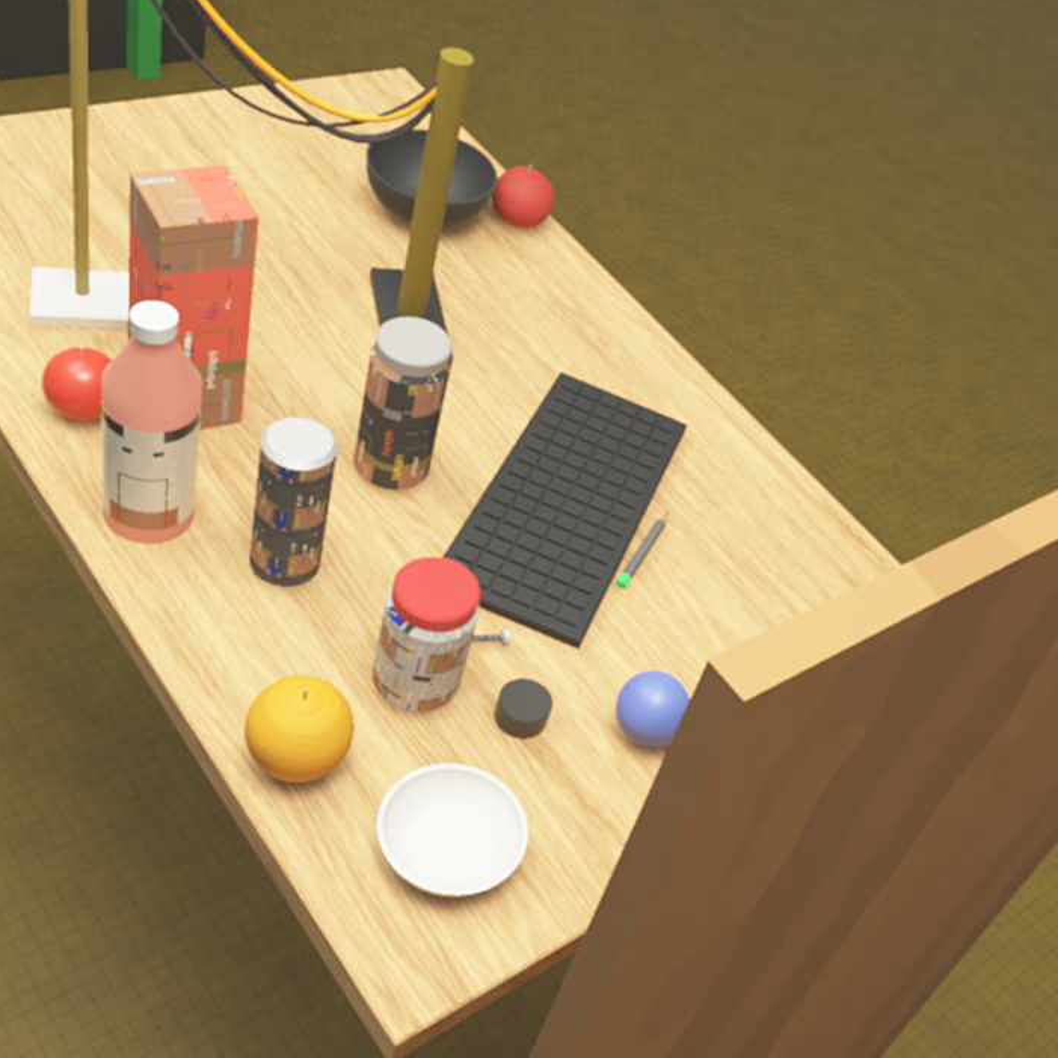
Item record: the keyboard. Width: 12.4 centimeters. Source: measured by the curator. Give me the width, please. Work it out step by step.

Physical size: about 12.4 cm (from the question)
So the width is 12.4 cm.
